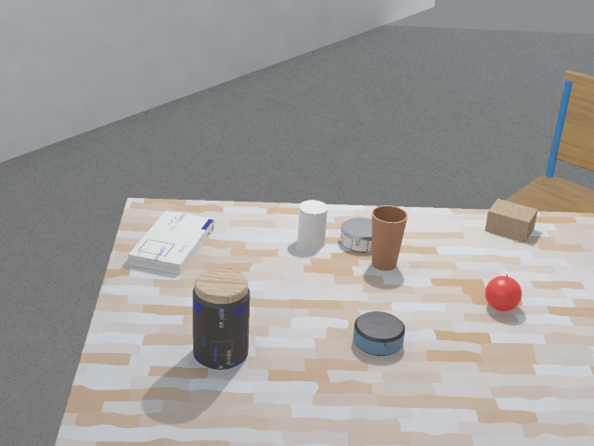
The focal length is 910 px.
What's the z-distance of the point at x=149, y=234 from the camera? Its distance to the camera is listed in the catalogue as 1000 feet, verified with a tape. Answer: I think there's been a mix-up: it looks like 5.7 feet, not 1000 feet.
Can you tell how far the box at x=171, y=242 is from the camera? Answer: 5.6 feet
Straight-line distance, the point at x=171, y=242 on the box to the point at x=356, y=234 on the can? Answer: 1.2 feet
